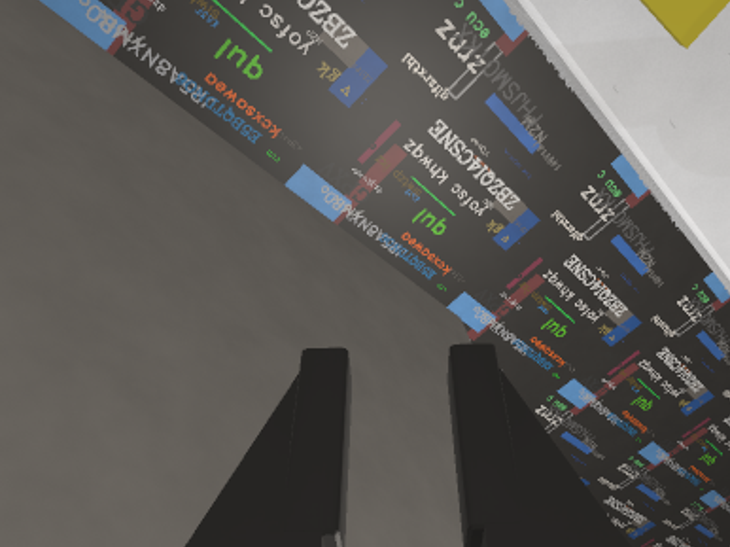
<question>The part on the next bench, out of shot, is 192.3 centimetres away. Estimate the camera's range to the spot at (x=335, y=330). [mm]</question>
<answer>773 millimetres</answer>
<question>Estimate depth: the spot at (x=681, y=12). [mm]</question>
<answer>165 millimetres</answer>
